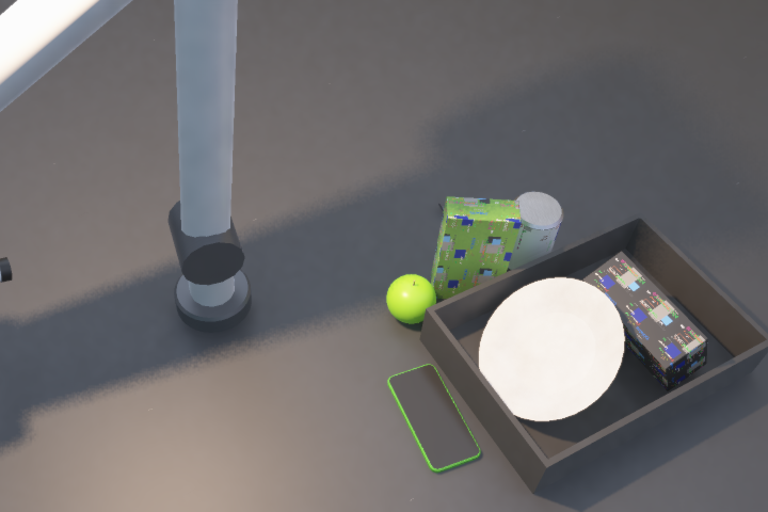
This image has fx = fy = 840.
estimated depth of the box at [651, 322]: 108 cm
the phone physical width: 7 cm
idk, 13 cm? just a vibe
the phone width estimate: 7 cm
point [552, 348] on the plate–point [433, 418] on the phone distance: 19 cm
